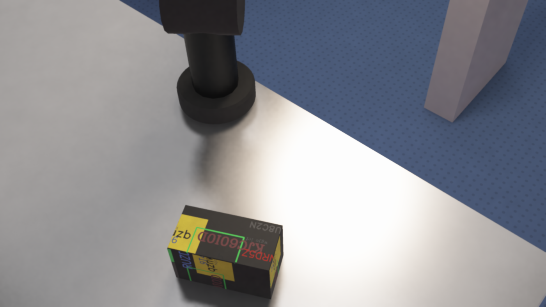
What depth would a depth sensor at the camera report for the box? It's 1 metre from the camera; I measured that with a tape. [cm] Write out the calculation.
Distance from the camera: about 100.0 cm (as stated)
So the depth is 100.0 cm.
